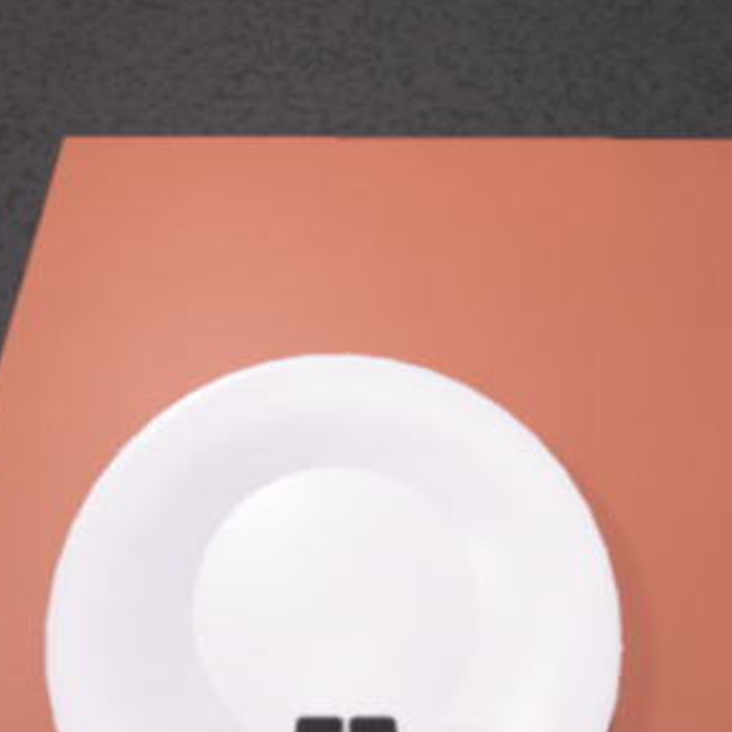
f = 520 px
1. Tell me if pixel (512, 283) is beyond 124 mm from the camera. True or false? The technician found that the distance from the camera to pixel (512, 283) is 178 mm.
true
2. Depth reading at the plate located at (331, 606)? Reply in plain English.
The camera is 110 mm from the plate located at (331, 606).
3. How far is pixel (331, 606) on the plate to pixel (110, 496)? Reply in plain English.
Straight line: 57 mm.
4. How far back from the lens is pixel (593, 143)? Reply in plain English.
That's 221 mm.
